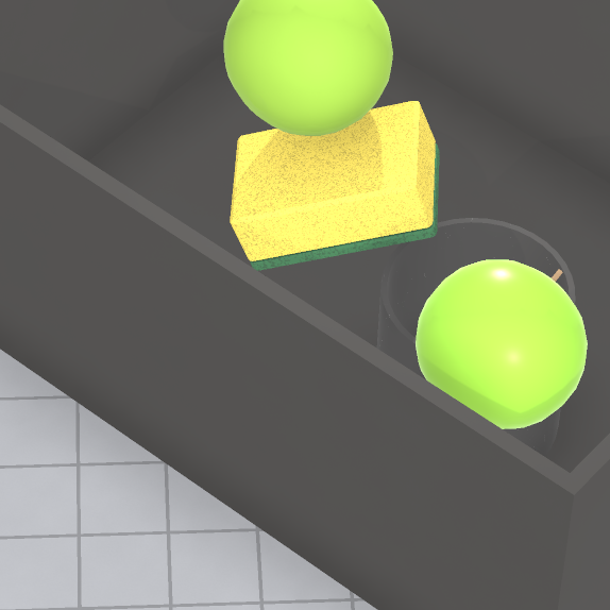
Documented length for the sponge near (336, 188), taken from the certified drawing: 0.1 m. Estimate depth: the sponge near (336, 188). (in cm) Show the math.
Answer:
Actual size ≈ 10.0 cm (as stated)
Edges: (232, 207), (437, 165)
Size in pixels = √((437 − 232)² + (207 − 165)²) = 209 px
Focal length ≈ 3180 px
Depth = focal length × actual size ÷ size in pixels = 3180 × 10.0 ÷ 209 = 152.2 cm
